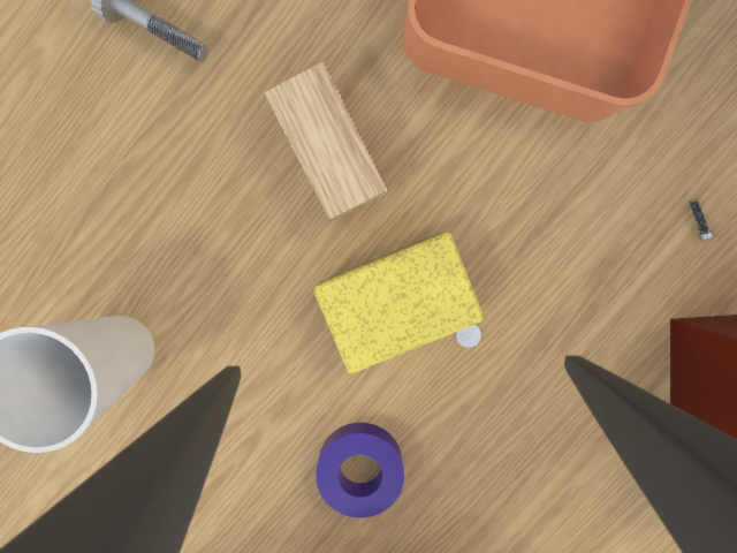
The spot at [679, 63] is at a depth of 12.8 in.
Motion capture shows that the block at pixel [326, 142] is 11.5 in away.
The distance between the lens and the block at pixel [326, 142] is 11.5 in.
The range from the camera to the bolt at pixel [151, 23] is 12 in.
